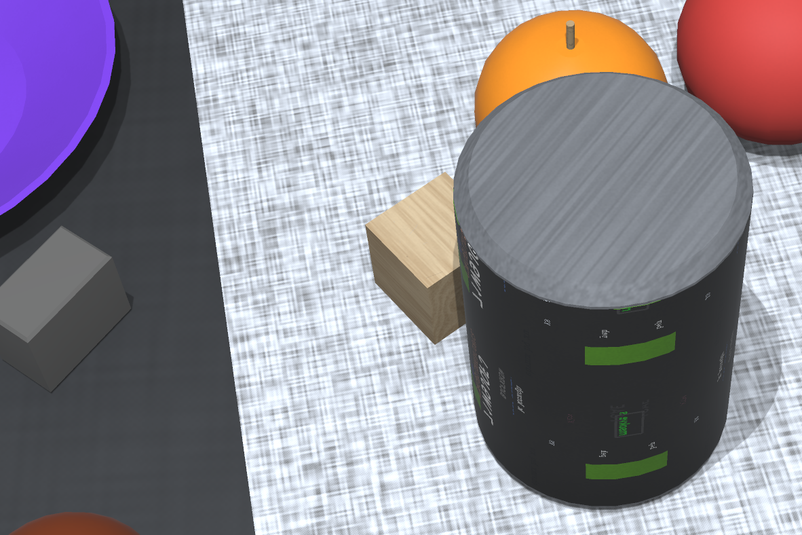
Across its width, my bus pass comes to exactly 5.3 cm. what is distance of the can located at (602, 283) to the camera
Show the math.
True size ≈ 7.2 cm
Endpoints: (461, 272), (740, 305)
Size in pixels = √((740 - 461)² + (305 - 272)²) = 281 px
Focal length ≈ 1800 px
Distance from the camera = focal length × true size / size in pixels = 1800 × 7.2 / 281 = 46.1 cm
